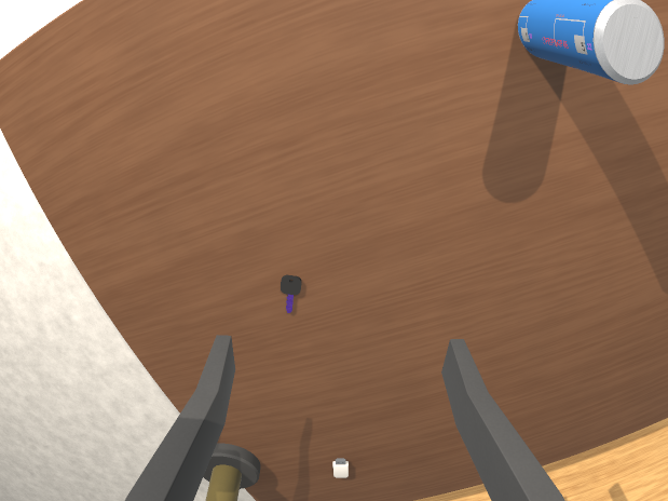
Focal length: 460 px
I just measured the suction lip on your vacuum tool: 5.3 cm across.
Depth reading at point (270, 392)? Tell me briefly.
Close to 52.2 cm.

